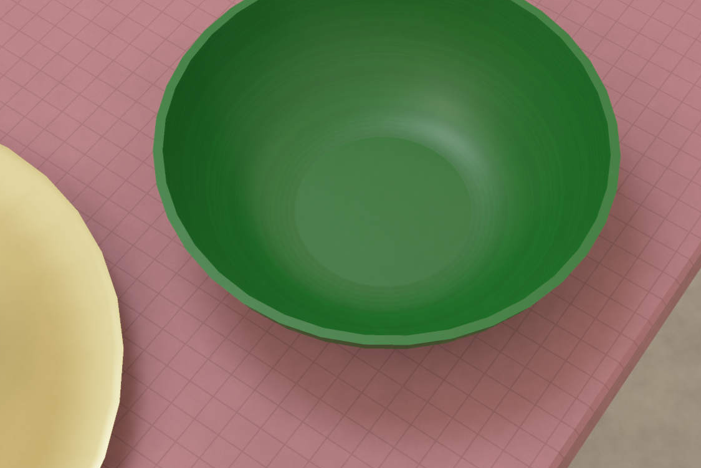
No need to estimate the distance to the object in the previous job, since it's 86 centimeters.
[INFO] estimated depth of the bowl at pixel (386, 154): 48.7 centimeters
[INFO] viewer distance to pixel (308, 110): 48.9 centimeters
